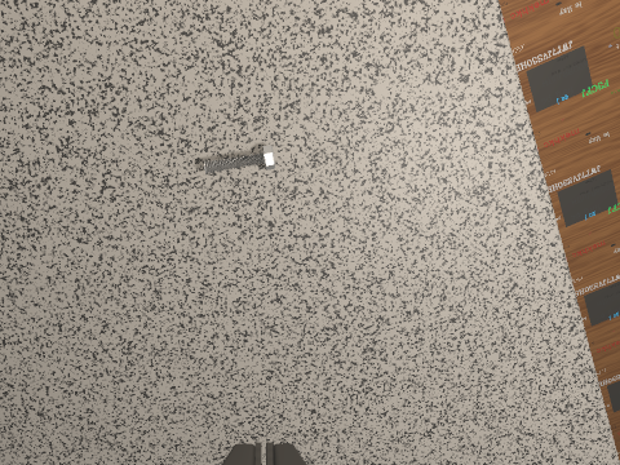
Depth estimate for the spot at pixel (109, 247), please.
Roughly 294 mm.
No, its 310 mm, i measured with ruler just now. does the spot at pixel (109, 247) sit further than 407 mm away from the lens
No.
